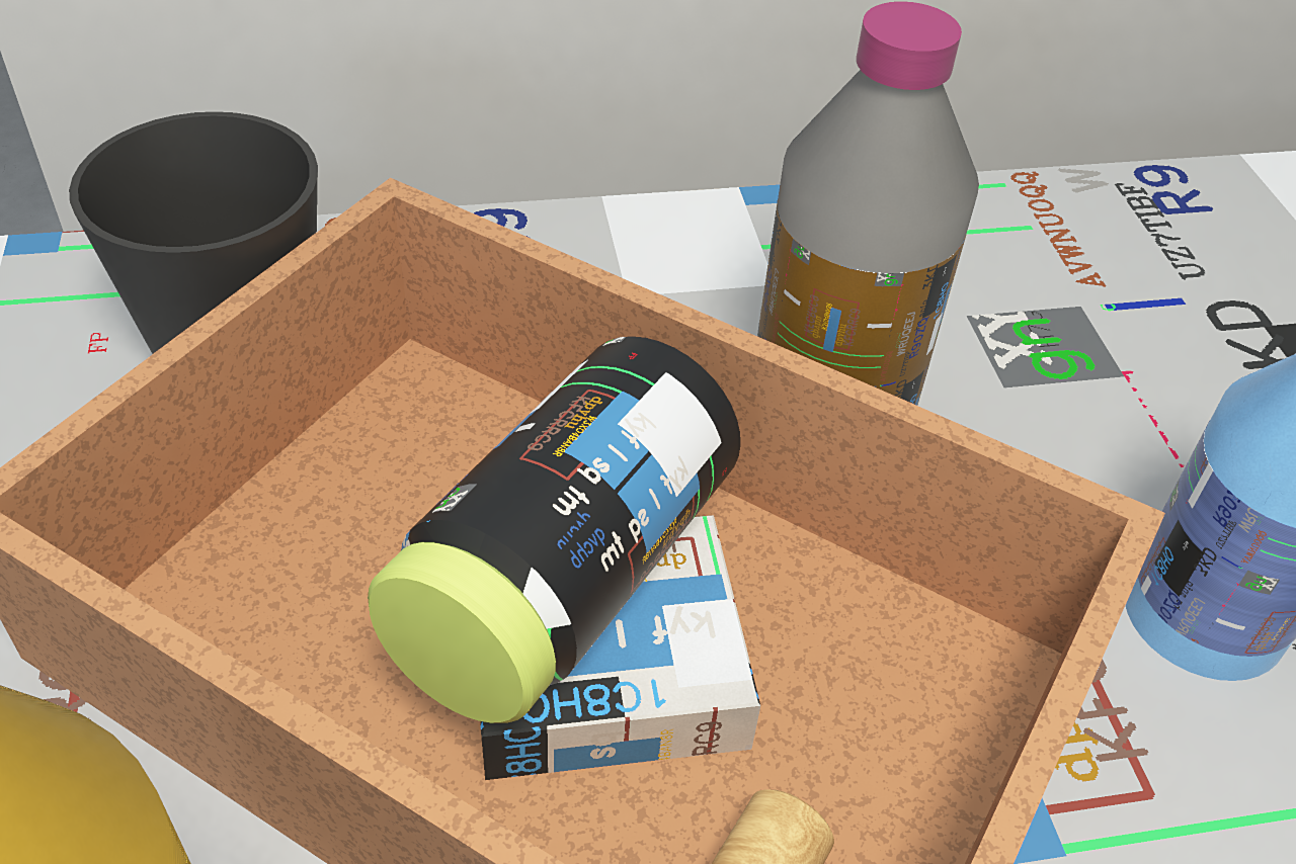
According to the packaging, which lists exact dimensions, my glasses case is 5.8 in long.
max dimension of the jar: 5.2 in.
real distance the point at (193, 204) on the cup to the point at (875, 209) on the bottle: 10.8 in.
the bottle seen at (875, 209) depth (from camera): 15.9 in.
